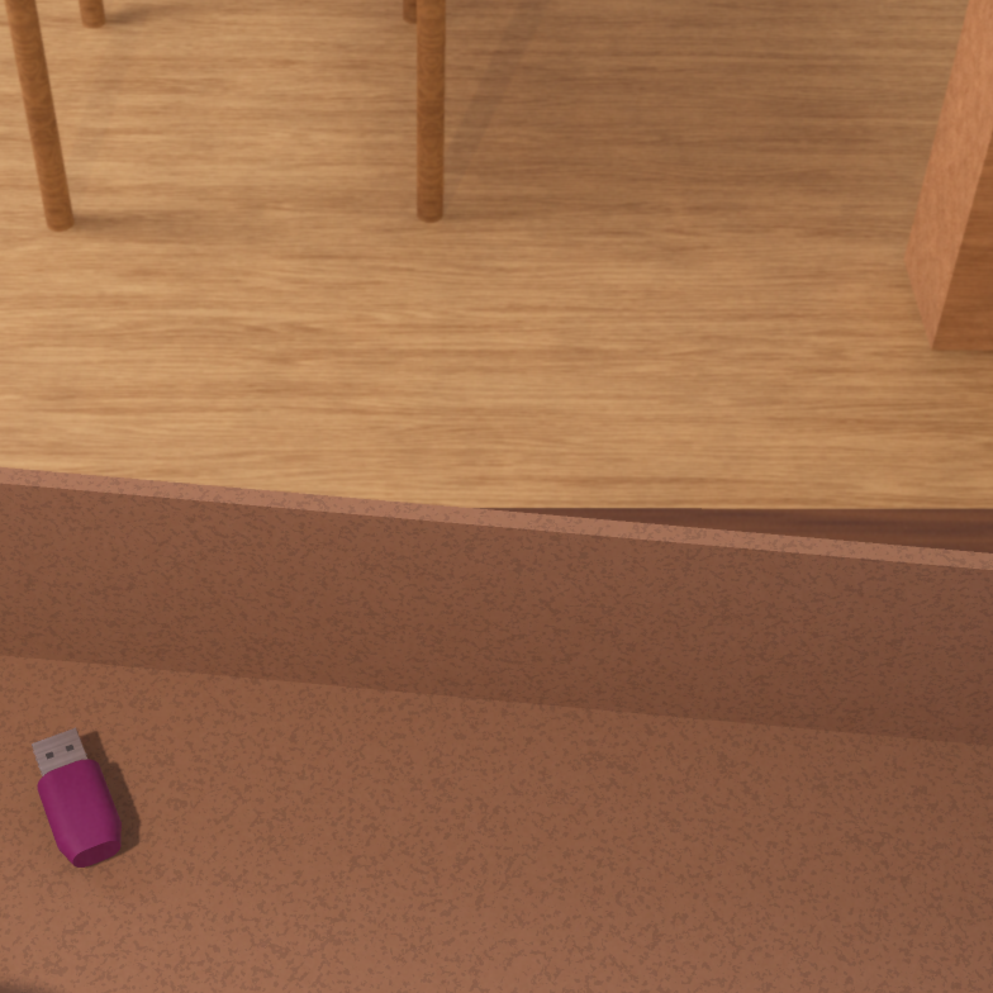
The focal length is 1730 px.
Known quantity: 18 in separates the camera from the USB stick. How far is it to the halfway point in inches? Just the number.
9
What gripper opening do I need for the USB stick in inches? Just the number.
0.7
